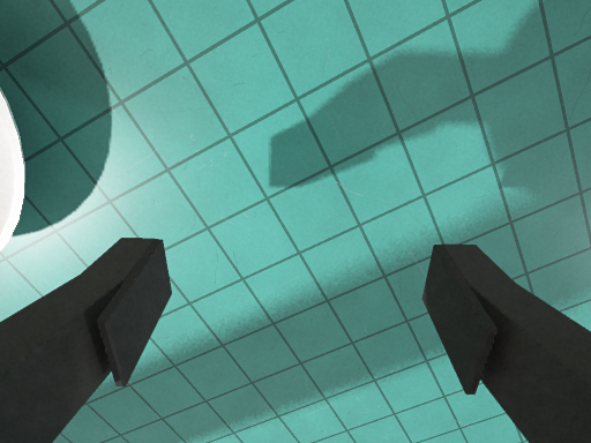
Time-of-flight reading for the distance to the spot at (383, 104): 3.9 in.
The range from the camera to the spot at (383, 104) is 3.9 in.
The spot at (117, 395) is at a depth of 5.6 in.
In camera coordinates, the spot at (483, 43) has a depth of 3.7 in.
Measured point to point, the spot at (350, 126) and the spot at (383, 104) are 0.4 in apart.
